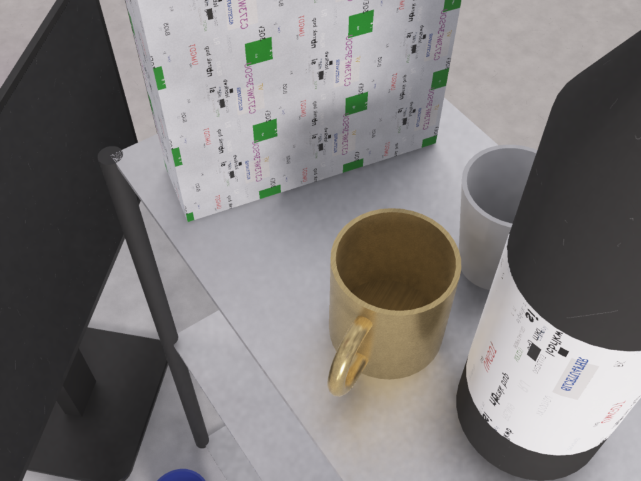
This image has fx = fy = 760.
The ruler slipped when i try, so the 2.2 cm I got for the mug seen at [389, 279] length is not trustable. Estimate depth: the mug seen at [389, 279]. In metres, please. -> 0.509 m
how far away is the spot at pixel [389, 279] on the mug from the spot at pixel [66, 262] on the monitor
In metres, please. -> 0.529 m
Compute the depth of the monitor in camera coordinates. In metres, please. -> 0.907 m
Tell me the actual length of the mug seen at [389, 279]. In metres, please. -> 0.104 m
